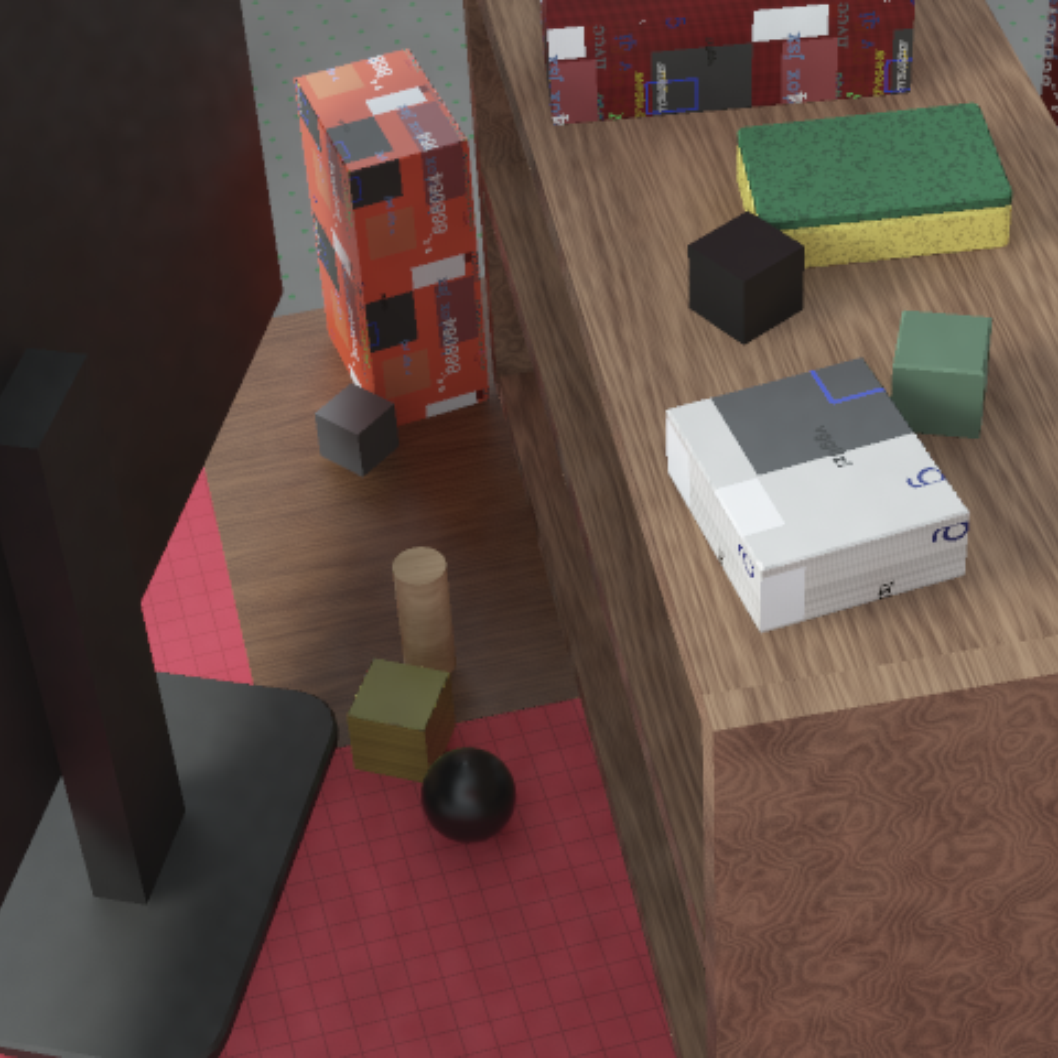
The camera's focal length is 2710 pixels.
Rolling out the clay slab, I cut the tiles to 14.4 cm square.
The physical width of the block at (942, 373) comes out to 3.2 cm.
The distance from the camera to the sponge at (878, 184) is 102.9 cm.
